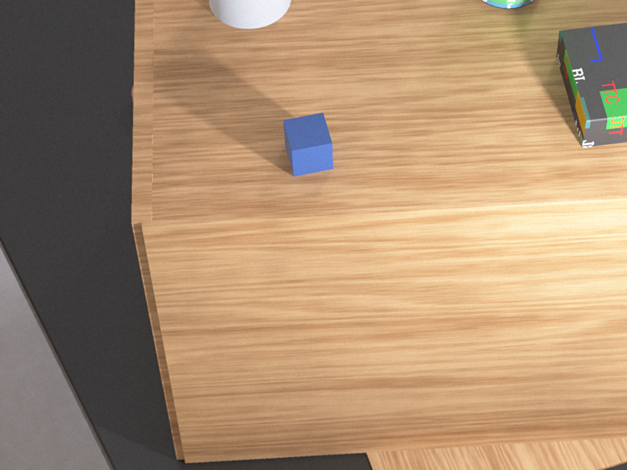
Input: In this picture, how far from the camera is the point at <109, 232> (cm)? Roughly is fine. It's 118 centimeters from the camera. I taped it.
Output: 118 centimeters
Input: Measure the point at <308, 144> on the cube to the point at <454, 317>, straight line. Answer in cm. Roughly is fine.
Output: 14 centimeters
